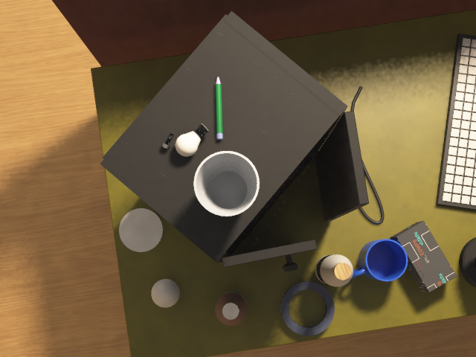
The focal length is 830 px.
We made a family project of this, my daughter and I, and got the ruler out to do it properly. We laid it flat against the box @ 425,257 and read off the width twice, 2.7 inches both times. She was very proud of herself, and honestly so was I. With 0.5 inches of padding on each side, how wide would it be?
3.7 inches.
